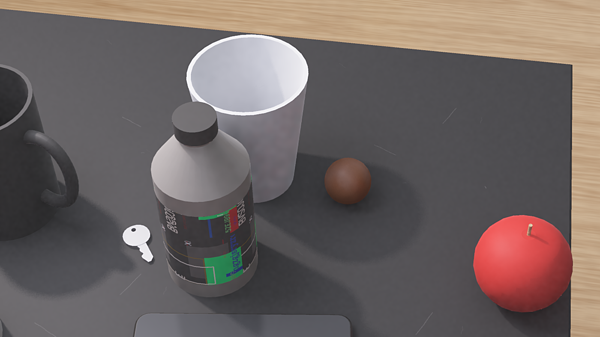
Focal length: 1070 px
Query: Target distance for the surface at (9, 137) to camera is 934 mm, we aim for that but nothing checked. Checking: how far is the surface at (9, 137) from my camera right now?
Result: approx. 772 mm
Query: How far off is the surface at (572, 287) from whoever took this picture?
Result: approx. 1559 mm
